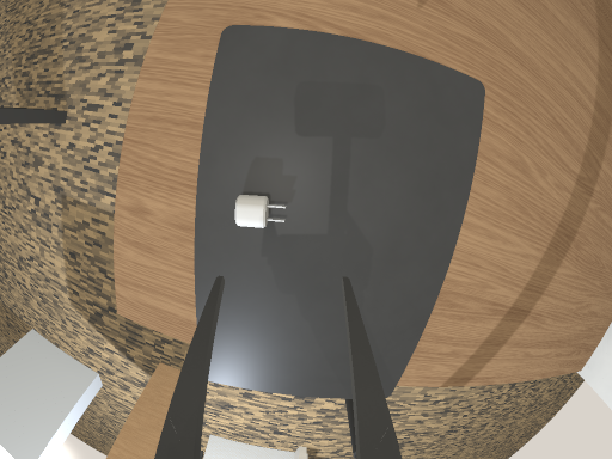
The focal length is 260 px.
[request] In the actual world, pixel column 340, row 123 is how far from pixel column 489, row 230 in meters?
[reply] 0.21 metres
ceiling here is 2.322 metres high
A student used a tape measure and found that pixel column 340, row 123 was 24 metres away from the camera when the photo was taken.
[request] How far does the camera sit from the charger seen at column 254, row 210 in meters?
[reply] 0.223 metres
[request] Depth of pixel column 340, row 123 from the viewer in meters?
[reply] I think there's been a mix-up: it looks like 0.224 metres, not 24 metres.
